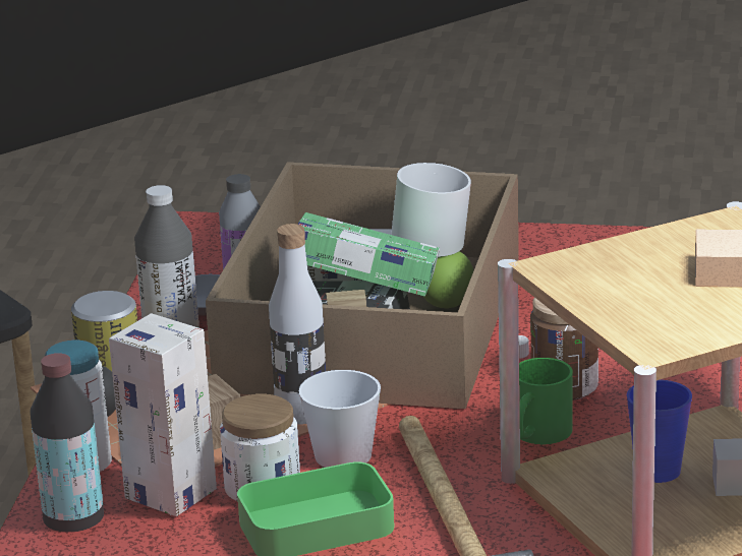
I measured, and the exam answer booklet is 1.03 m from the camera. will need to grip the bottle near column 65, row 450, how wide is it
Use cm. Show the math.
Distance ≈ 257.5 cm
Opposite edges: (33, 446), (95, 439)
Apparent span = √((95 − 33)² + (446 − 439)²) = 62 px
Focal length ≈ 2460 px
Actual span = distance × apparent span / focal length = 257.5 × 62 / 2460 = 6.5 cm
